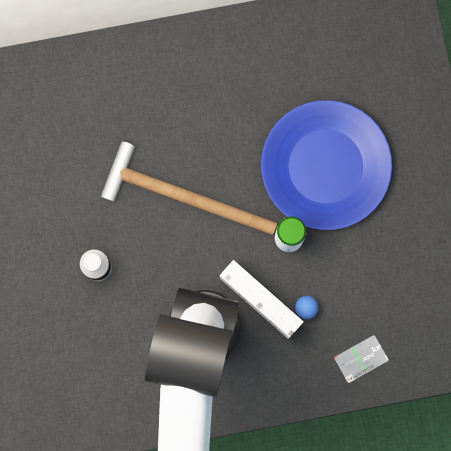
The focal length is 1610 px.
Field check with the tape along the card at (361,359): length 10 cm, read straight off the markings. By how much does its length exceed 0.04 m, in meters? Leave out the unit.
0.06
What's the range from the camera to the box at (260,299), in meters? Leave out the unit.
3.42
